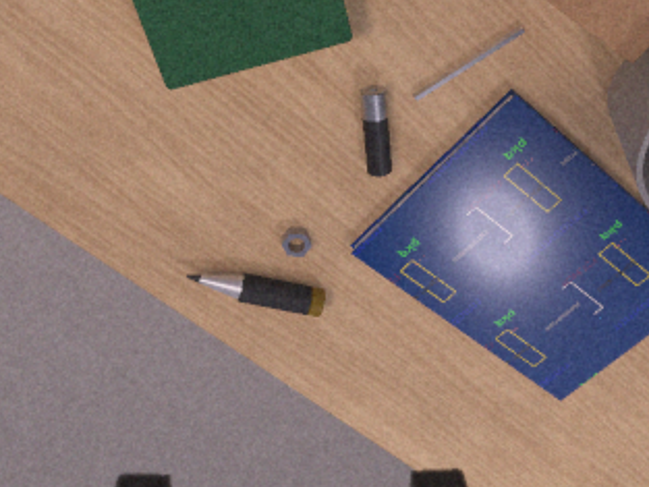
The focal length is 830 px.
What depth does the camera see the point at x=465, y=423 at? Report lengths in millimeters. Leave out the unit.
595
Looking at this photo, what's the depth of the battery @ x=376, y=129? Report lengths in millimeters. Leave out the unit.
447
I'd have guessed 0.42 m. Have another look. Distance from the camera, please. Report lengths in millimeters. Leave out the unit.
447
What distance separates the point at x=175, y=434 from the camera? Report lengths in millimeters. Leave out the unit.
1528
